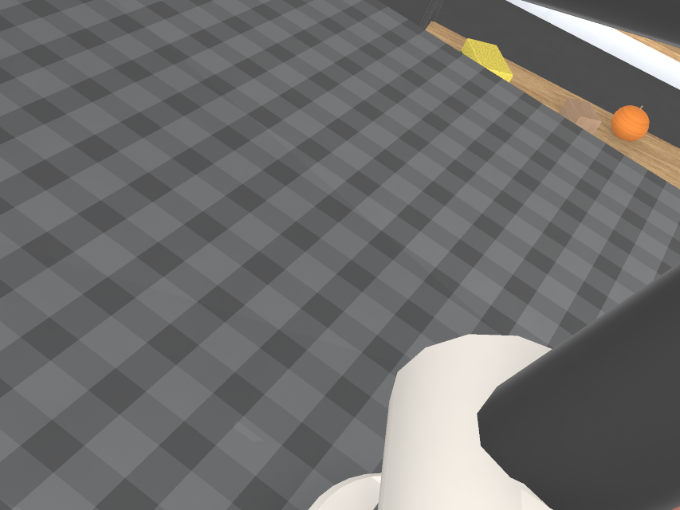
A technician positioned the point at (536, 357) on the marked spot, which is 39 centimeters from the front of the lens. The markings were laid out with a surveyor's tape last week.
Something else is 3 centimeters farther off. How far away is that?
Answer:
42 centimeters.
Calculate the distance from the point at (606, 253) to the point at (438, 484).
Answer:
49 centimeters.
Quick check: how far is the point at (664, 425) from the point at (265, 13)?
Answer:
67 centimeters.
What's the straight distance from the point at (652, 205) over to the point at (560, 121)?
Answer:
13 centimeters.
